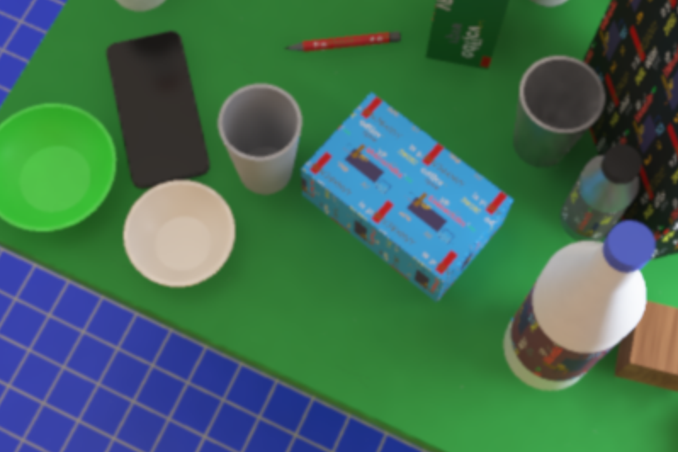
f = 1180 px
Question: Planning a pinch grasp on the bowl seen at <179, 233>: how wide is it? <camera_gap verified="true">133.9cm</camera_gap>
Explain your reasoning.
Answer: Distance: about 133.9 cm (as stated)
Edges: (131, 209), (227, 257)
Apparent span = sqrt((227 - 131)^2 + (257 - 209)^2) = 107 px
Real span = distance * apparent span / focal length = 133.9 * 107 / 1180 = 12.1 cm
